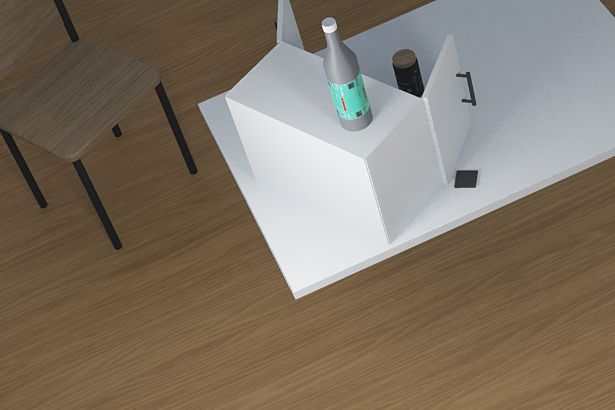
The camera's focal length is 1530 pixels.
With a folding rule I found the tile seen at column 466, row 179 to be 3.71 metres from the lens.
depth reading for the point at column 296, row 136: 3.56 metres.
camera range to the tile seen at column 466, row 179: 3.71 metres.
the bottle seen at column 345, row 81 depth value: 3.37 metres.
